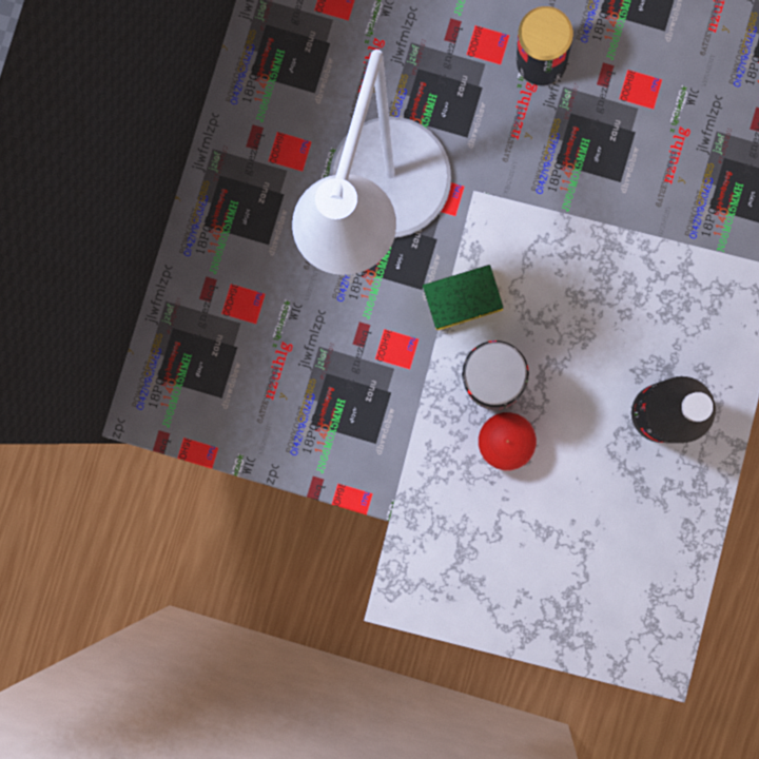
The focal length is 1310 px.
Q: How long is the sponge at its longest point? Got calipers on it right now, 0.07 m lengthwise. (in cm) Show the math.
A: Real size ~ 7.0 cm (as stated)
Answer: 7.0 cm
